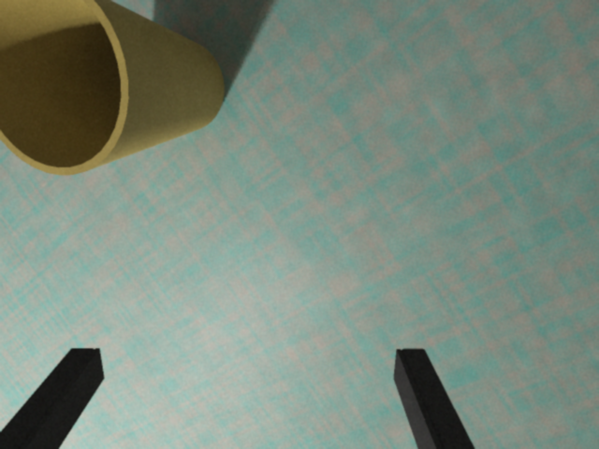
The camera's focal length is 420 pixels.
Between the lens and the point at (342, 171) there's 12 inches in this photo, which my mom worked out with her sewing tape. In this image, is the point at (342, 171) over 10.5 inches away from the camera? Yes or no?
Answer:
yes
